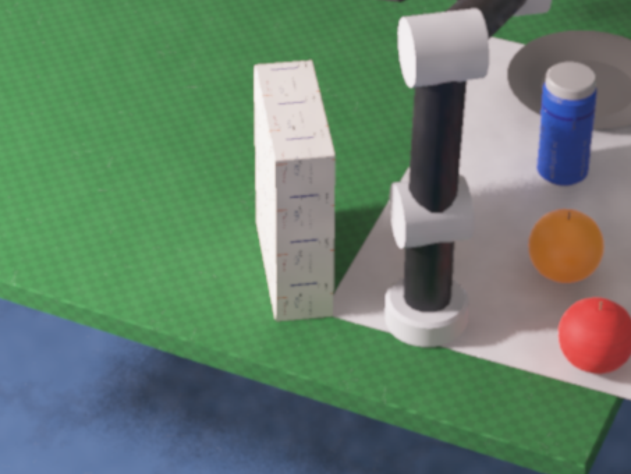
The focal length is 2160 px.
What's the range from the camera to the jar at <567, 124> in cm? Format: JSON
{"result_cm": 247}

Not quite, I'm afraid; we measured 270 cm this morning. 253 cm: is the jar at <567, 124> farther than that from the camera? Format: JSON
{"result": true}

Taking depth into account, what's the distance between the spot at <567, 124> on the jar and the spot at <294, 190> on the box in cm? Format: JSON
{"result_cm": 43}

